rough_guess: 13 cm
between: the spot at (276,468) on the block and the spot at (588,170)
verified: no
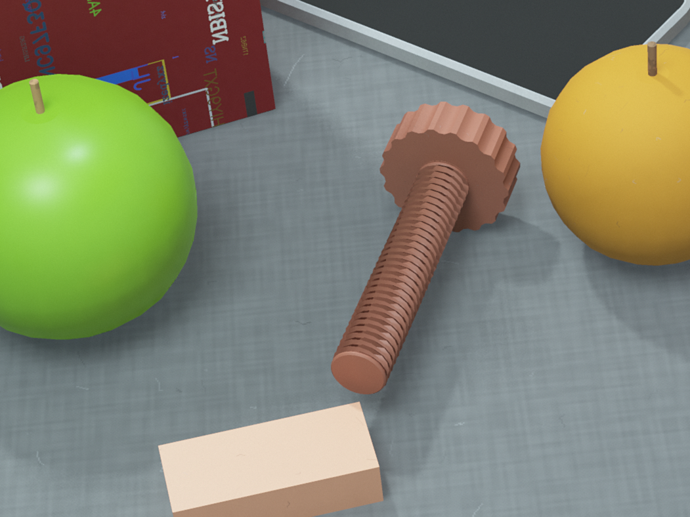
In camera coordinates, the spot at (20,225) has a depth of 67 cm.
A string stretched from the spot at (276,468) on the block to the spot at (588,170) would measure 12 cm.
